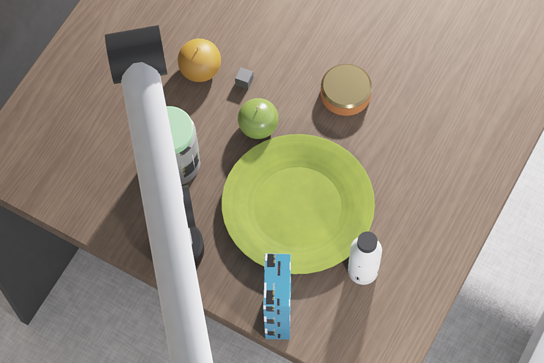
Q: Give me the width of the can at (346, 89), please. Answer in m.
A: 0.08 m
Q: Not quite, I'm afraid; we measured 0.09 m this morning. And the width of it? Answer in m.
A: 0.09 m
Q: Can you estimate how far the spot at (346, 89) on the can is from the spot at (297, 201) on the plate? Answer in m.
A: 0.22 m
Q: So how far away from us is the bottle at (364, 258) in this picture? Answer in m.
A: 1.94 m
